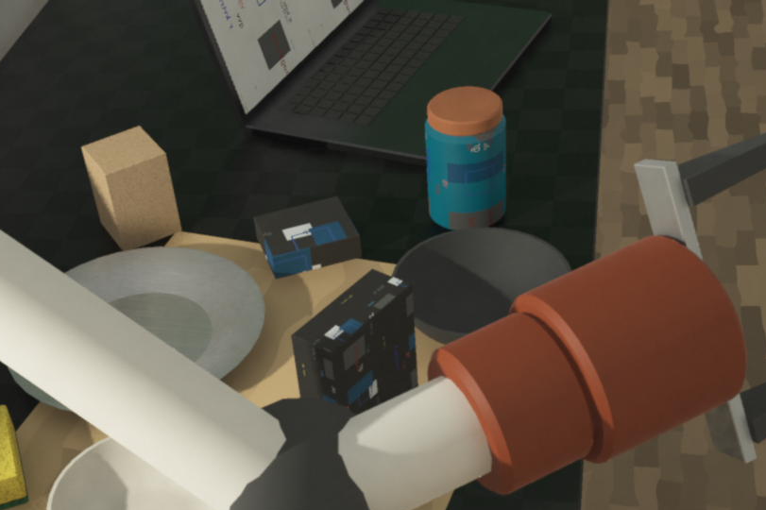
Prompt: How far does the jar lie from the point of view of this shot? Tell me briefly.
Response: Approximately 110.3 centimetres.

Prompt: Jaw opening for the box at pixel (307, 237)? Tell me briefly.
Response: Looks like 8.9 centimetres.

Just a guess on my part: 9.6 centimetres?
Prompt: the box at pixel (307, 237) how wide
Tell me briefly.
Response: roughly 8.9 centimetres

